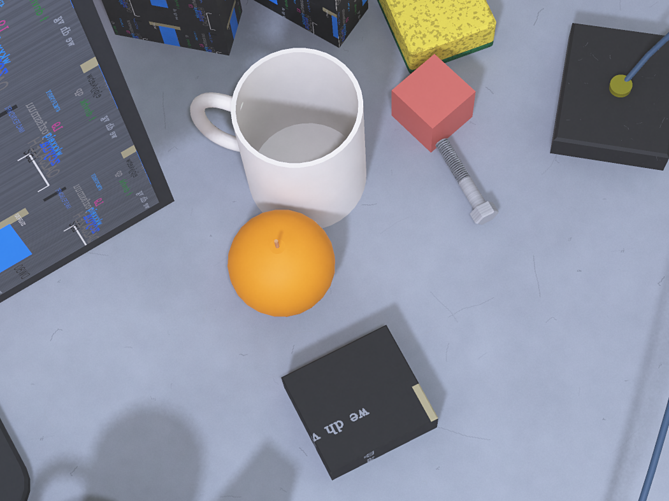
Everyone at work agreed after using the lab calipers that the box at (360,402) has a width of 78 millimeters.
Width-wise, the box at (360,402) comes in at 78 millimeters.
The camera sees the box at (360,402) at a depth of 860 millimeters.
